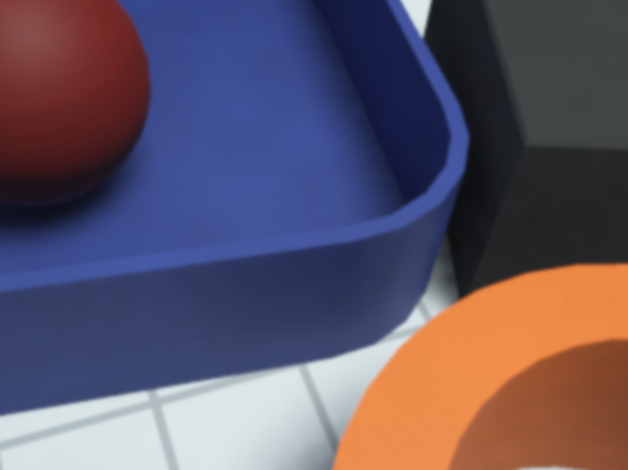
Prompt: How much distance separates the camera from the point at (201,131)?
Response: 21.6 cm

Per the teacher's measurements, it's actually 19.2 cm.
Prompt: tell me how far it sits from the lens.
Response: 19.2 cm

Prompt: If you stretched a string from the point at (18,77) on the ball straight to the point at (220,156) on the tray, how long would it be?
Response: 5.8 cm

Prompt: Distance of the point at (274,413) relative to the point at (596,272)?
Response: 6.3 cm

